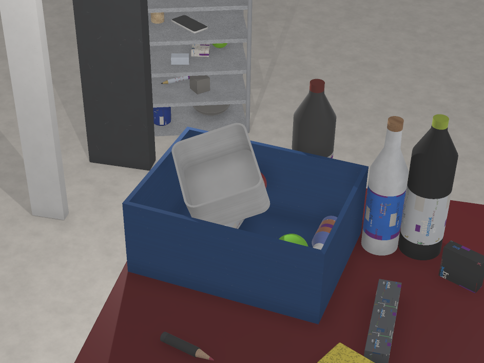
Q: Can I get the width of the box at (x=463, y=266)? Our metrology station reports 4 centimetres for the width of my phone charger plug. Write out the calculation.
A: Distance from the camera ≈ 174.9 cm
Edges: (442, 257), (483, 276)
Apparent size = √((483 - 442)² + (276 - 257)²) = 45 px
Focal length ≈ 900 px
Real size = distance from the camera × apparent size / focal length = 174.9 × 45 / 900 = 8.7 cm
